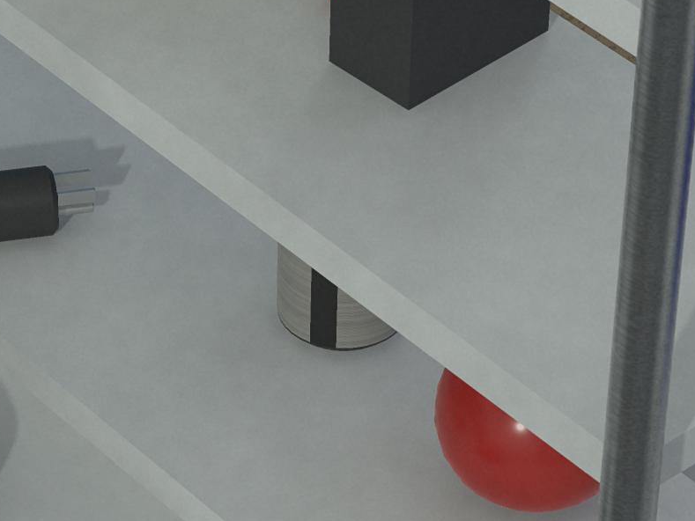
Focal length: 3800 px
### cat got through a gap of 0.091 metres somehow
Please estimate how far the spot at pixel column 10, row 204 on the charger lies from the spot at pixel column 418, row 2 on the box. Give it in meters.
~0.28 metres

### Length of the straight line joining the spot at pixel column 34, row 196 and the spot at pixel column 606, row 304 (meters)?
~0.35 metres

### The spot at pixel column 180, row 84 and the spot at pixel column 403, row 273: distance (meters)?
~0.13 metres

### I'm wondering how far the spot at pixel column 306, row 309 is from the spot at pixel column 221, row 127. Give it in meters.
~0.17 metres

